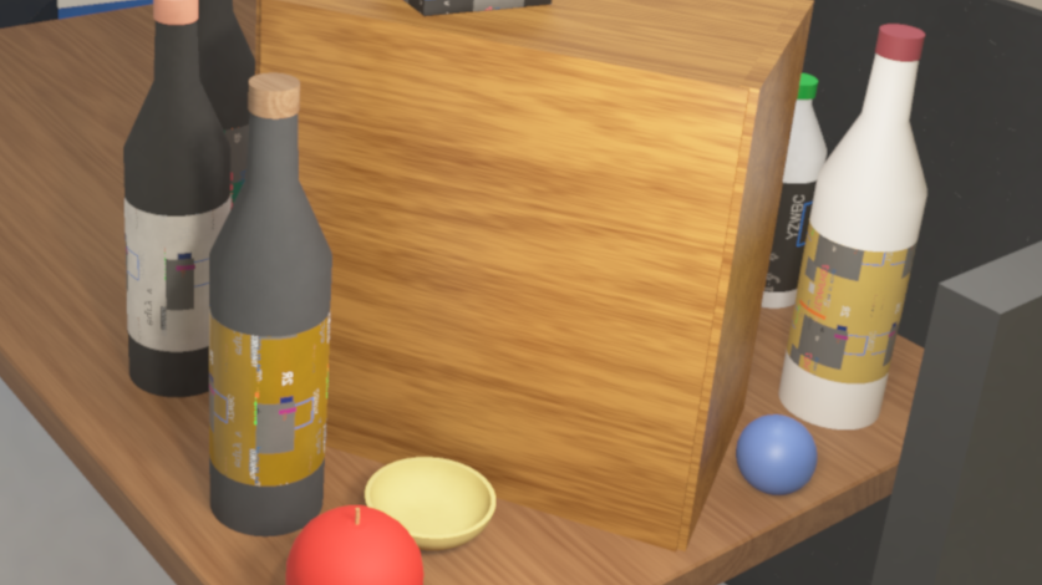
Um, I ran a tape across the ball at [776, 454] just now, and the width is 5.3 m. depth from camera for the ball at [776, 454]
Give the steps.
5.3 m can't be right, so I'll go by the picture.
Physical size ≈ 5.3 cm
Edge pixels: (736, 454), (816, 454)
Size in the image = 816 − 736 = 80 px
Focal length ≈ 1500 px
Distance from the camera = focal length × physical size ÷ size in the image = 1500 × 5.3 ÷ 80 = 99.4 cm
